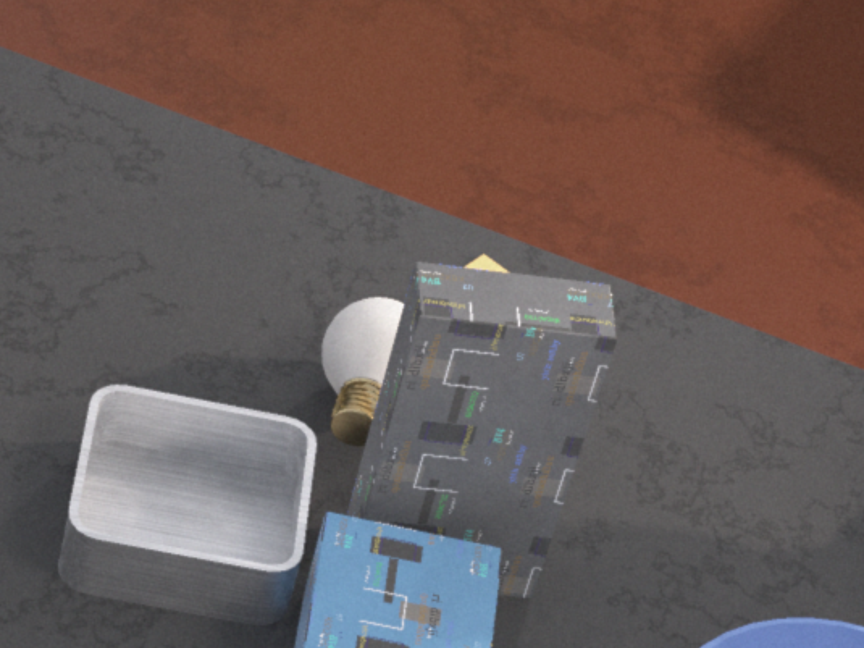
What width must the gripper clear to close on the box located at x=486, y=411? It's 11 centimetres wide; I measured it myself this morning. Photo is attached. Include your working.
Physical span ≈ 11.0 cm (from the question)
So the width is 11.0 cm.
